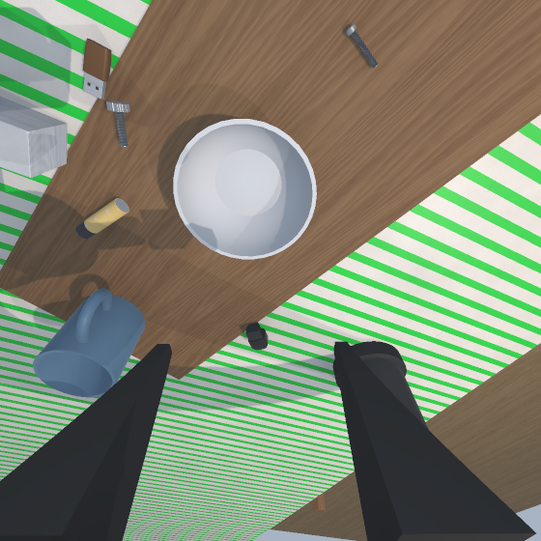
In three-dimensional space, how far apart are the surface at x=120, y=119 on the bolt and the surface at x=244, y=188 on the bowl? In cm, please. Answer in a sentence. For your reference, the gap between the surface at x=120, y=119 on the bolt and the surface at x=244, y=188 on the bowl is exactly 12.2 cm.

Measured point to point, the surface at x=120, y=119 on the bolt and the surface at x=244, y=188 on the bowl are 12.2cm apart.

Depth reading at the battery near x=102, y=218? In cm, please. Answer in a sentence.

The range from the camera to the battery near x=102, y=218 is 28.6cm.

